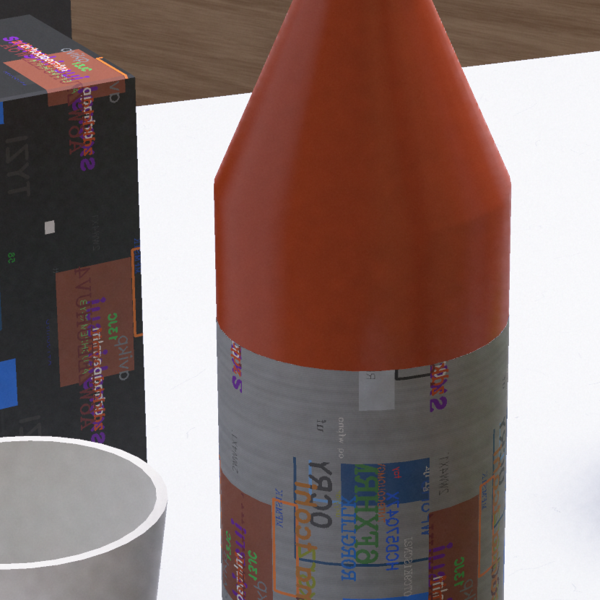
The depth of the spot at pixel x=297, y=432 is 76.2 centimetres.
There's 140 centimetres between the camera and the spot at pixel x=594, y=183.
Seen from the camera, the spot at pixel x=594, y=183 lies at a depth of 140 centimetres.
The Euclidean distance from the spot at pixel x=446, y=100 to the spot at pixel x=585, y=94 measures 72.8 centimetres.
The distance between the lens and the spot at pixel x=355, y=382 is 80.5 centimetres.
